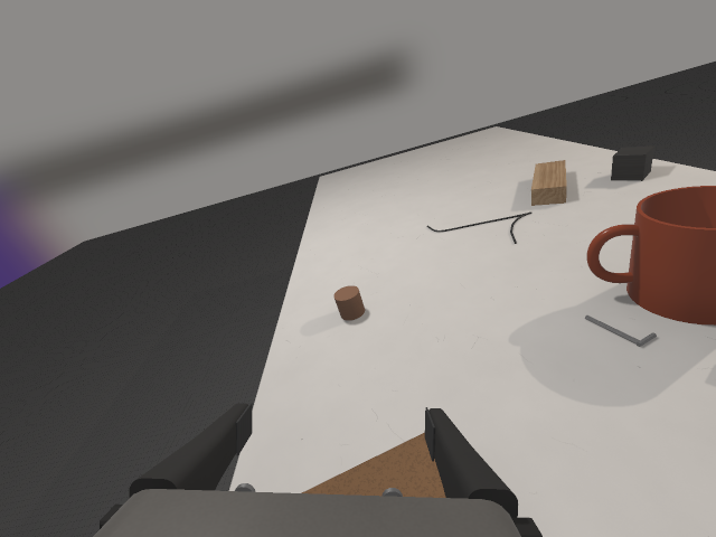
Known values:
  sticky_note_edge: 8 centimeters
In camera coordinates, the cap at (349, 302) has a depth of 40 centimeters.
